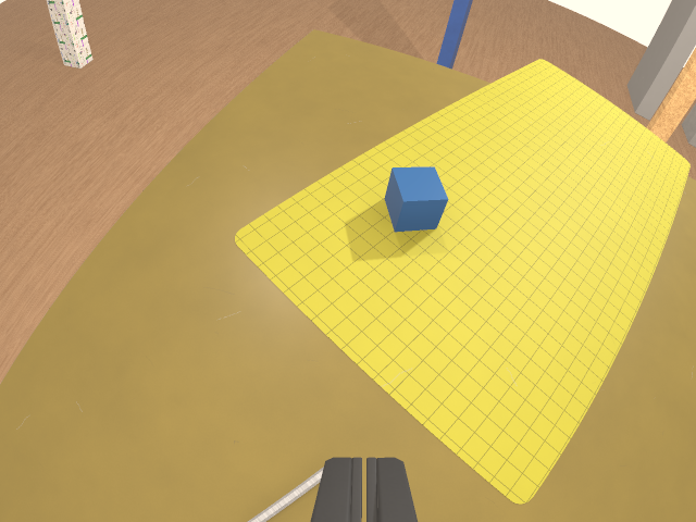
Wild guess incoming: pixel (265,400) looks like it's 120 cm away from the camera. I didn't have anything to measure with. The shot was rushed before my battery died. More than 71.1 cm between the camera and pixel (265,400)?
No
